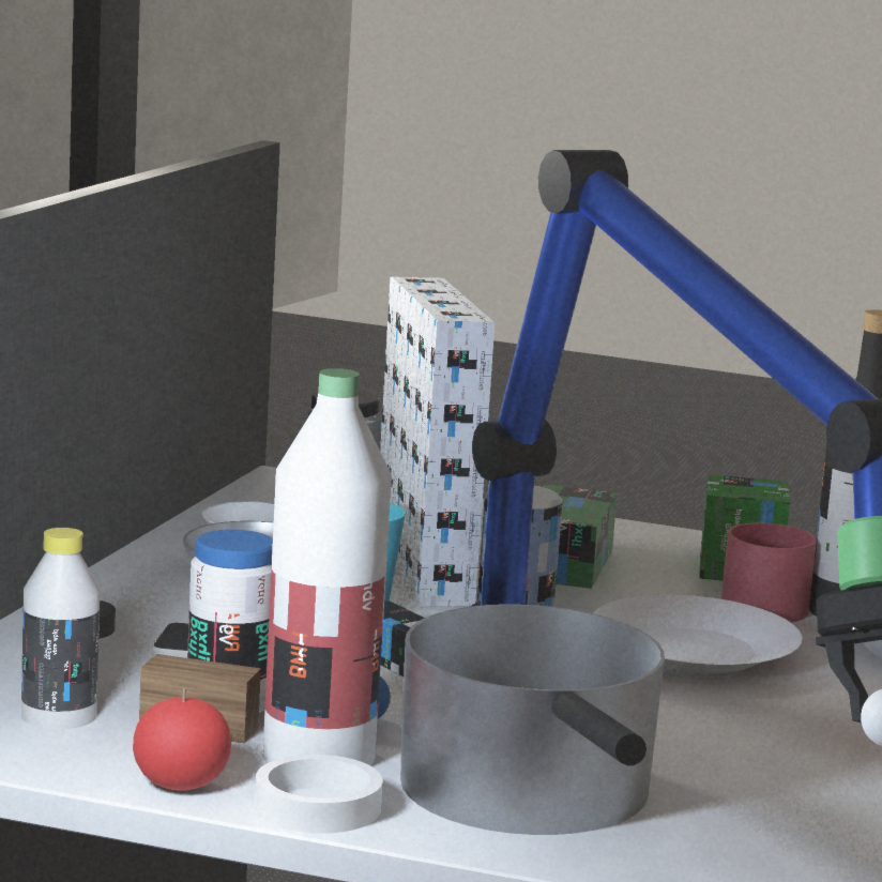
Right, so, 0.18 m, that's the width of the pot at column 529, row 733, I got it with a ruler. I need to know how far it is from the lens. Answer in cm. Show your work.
Actual size: about 18.0 cm (given)
Endpoints: (403, 715), (656, 724)
Size in pixels = sqrt((656 - 403)^2 + (724 - 715)^2) = 253 px
Focal length: about 2450 px
Depth = focal length * actual size / size in pixels = 2450 * 18.0 / 253 = 174.3 cm
